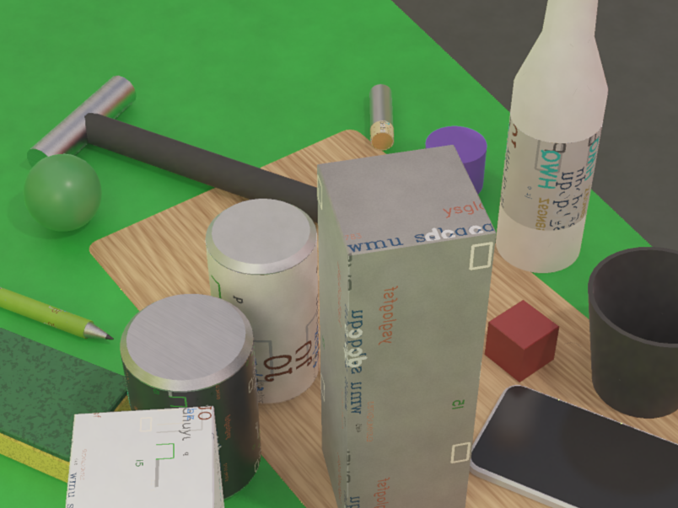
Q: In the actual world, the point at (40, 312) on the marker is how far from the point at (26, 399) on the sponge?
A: about 9.6 cm
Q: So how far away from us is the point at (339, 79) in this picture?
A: about 105.8 cm
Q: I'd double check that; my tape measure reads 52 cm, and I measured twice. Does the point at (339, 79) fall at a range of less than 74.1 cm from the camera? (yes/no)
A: yes
